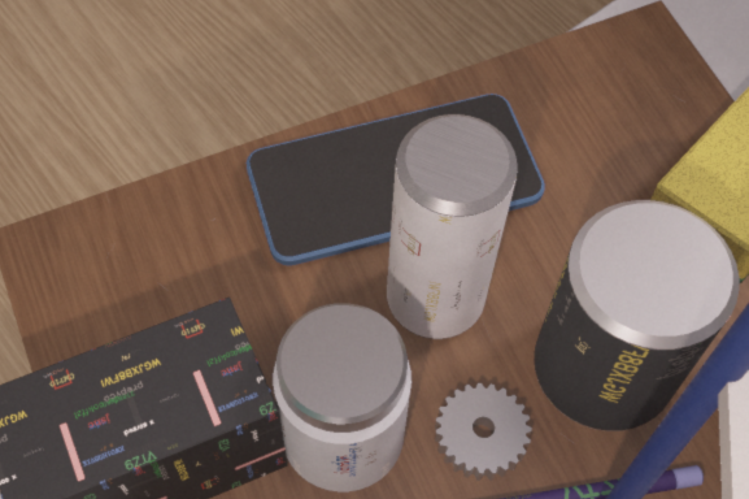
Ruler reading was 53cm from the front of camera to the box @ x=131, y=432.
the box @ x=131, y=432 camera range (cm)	53
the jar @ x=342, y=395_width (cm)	6.5
